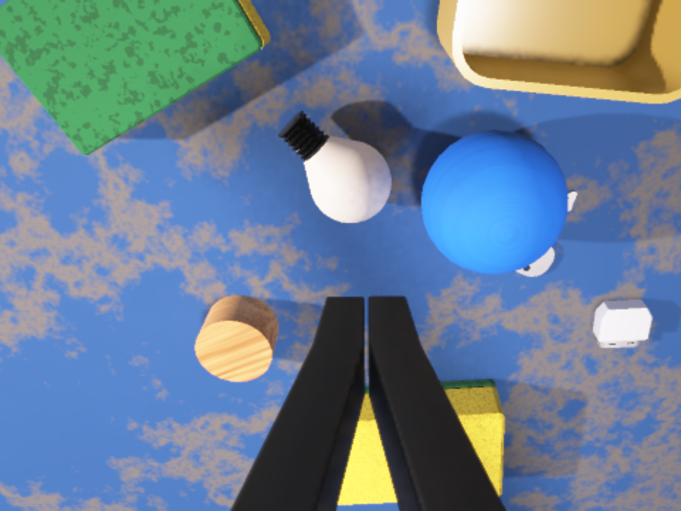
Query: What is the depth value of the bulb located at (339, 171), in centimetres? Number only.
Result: 24
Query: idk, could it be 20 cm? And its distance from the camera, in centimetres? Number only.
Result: 24
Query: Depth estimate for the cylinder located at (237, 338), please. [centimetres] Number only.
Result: 31
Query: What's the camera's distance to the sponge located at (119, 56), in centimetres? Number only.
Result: 23
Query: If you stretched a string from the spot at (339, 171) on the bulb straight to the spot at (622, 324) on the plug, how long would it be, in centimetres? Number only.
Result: 18
